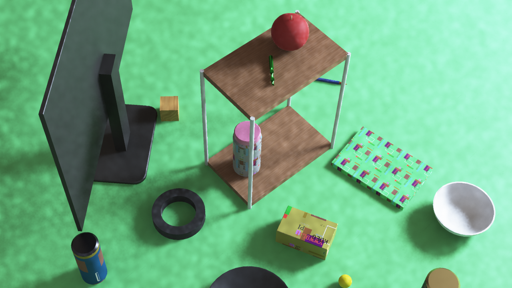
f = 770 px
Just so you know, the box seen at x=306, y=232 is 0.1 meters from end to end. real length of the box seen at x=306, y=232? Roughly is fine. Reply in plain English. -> From what you told me, 0.1 meters.
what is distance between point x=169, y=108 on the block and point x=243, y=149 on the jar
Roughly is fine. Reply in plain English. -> Straight line: 0.2 meters.
